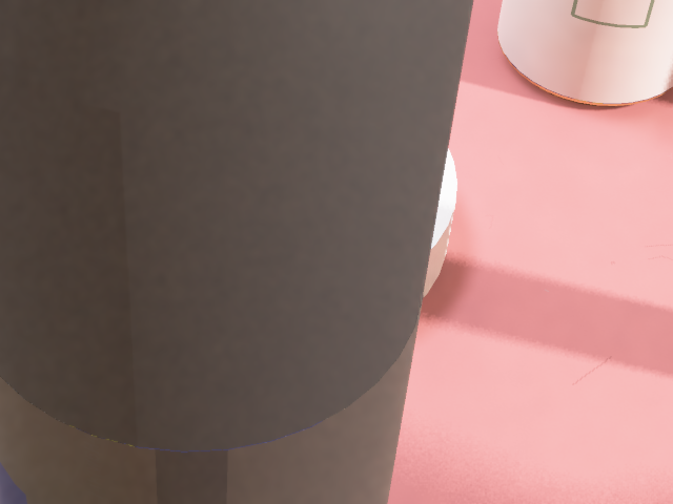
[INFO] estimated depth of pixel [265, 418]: 25 cm
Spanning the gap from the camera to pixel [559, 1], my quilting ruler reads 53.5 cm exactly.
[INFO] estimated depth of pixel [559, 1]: 53.5 cm
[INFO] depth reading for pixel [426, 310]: 49.2 cm
